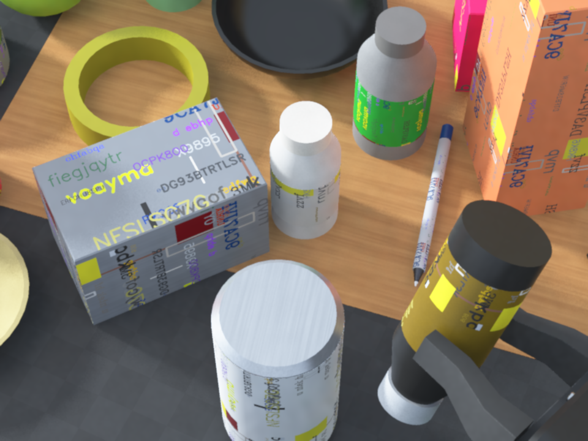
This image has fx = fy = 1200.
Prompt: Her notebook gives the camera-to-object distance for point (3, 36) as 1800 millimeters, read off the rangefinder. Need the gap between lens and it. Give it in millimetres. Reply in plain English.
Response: It's 1800 millimeters, as stated.

